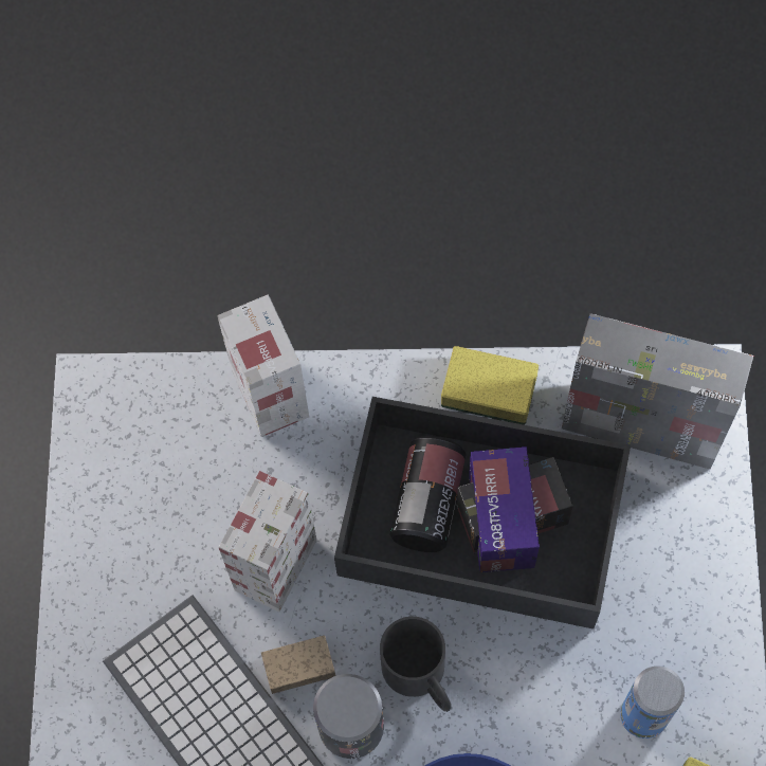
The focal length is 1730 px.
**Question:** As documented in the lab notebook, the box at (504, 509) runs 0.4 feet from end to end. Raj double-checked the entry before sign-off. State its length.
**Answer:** 0.4 feet.

